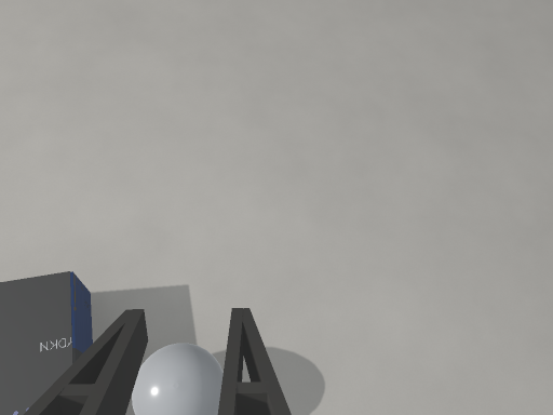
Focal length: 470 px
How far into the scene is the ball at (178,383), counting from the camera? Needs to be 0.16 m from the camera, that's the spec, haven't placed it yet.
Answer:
Around 0.2 m.
